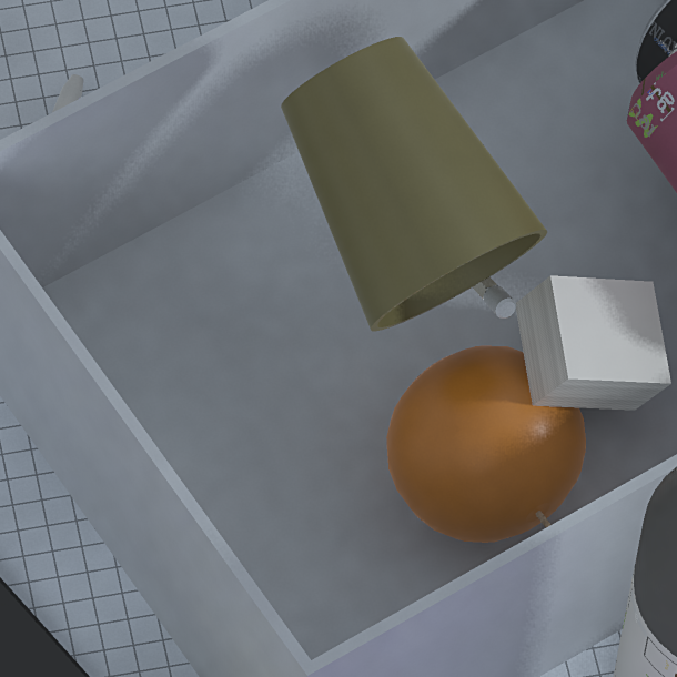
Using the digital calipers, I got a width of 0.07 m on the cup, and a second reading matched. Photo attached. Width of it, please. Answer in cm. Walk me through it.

Physical size = 7.0 cm (given)
Answer: 7.0 cm
